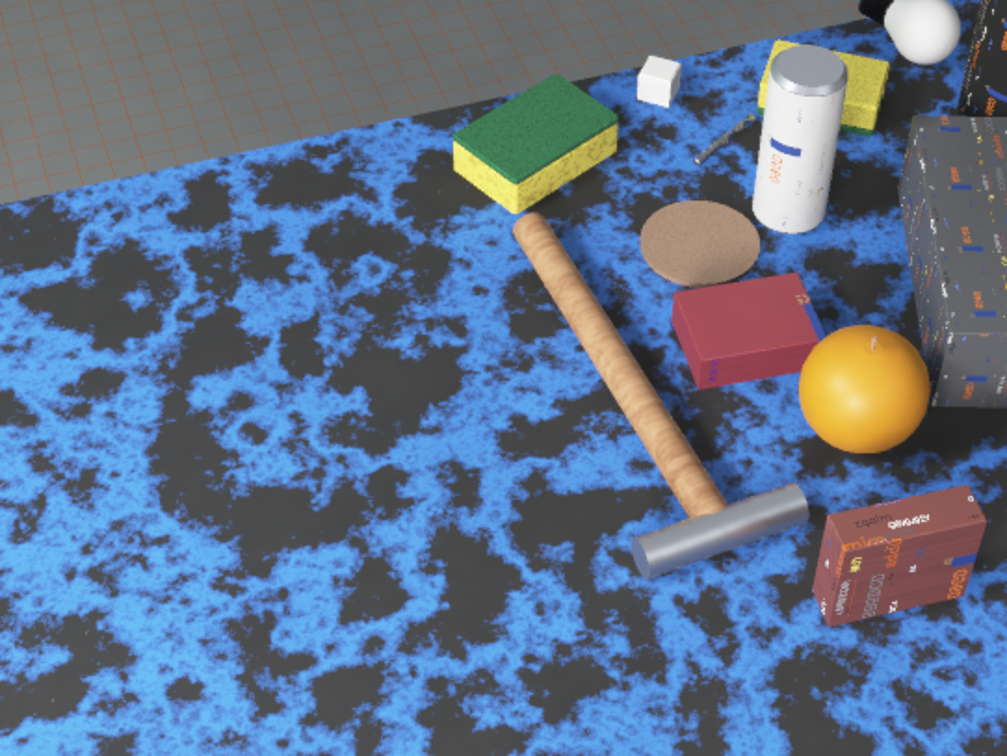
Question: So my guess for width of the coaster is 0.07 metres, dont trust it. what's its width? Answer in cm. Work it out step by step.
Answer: Distance from the camera ≈ 135.1 cm
Opposite edges: (640, 244), (758, 244)
Apparent size = 758 - 640 = 118 px
Focal length ≈ 1900 px
Real size = distance from the camera · apparent size / focal length = 135.1 · 118 / 1900 = 8.4 cm
